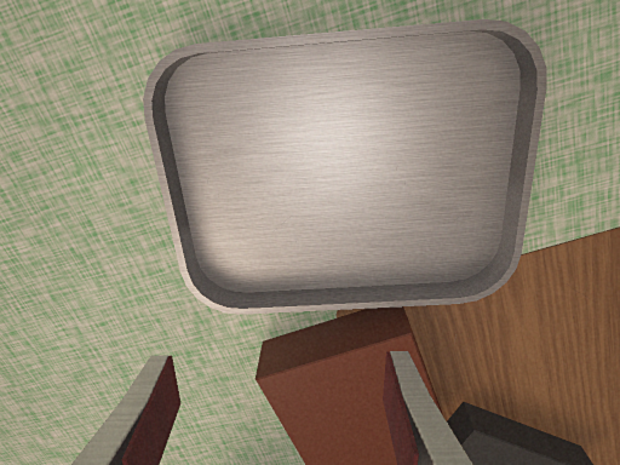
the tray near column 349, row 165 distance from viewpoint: 8.6 inches.
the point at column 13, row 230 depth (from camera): 9.6 inches.
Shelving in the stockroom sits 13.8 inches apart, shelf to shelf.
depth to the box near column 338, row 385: 9.4 inches.
